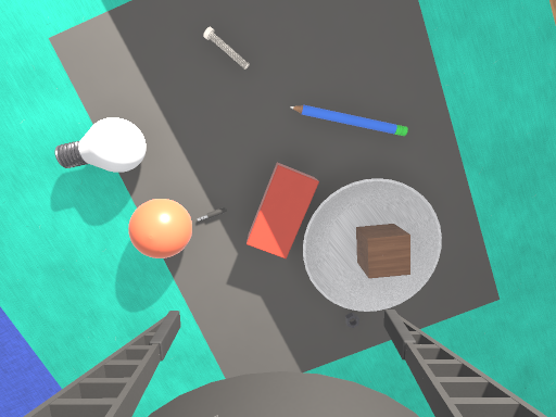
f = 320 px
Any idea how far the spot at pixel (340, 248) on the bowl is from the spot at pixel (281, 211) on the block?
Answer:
101 millimeters
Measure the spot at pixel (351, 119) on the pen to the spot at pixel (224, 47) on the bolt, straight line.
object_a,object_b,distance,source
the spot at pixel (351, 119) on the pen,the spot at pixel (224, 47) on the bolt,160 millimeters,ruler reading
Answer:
160 millimeters
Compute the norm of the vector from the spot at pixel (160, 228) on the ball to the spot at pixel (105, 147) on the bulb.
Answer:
96 millimeters
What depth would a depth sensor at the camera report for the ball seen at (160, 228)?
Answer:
325 millimeters
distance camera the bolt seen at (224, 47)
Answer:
341 millimeters
